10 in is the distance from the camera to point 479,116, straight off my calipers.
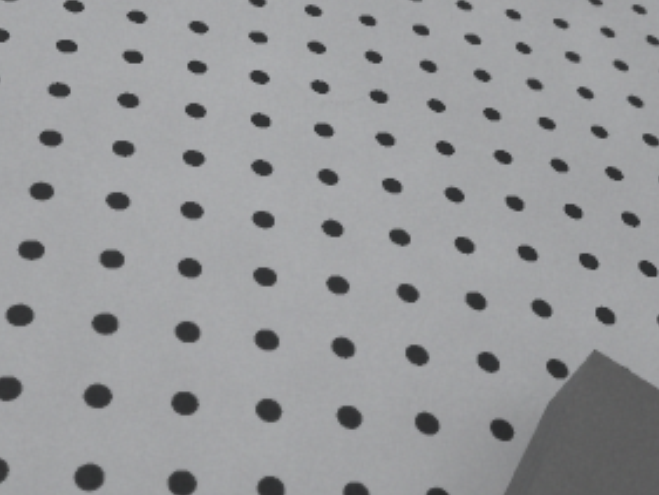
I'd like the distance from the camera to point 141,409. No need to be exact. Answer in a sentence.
Point 141,409 is at a depth of 7 in.
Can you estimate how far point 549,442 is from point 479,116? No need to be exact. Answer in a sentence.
The Euclidean distance from point 479,116 to point 549,442 measures 4 in.
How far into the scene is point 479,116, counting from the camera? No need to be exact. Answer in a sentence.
In camera coordinates, point 479,116 has a depth of 10 in.
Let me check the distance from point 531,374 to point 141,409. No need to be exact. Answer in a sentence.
The straight-line distance between point 531,374 and point 141,409 is 3 in.
